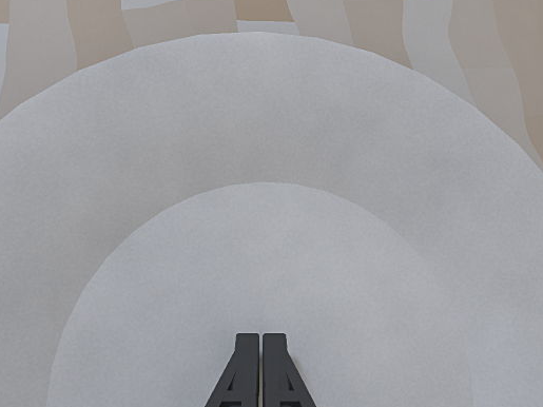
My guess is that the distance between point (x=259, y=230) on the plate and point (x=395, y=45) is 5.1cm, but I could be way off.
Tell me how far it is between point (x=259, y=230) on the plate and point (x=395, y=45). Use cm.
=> 8.4cm
